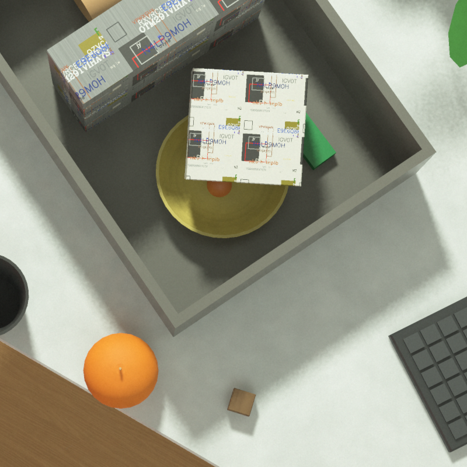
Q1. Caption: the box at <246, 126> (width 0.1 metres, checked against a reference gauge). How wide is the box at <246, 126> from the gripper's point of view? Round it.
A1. The answer is 0.1 metres.

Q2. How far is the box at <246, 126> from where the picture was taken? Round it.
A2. 1.4 metres from the camera.

